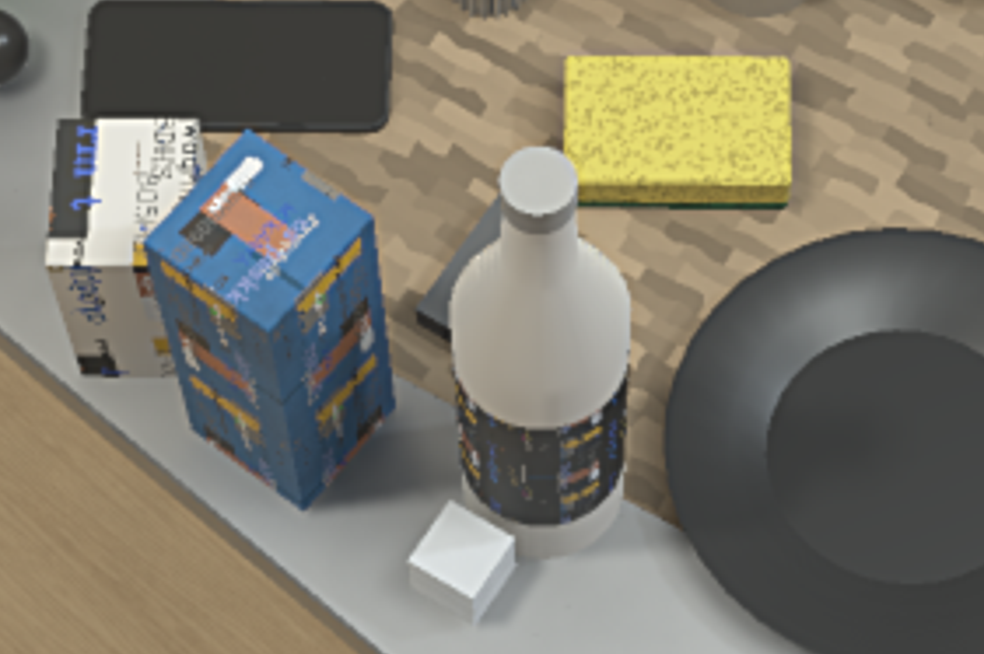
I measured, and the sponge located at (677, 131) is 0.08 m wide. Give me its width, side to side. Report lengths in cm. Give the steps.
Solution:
Physical span ≈ 8.0 cm, as given
No estimate is needed, so the answer is 8.0 cm.
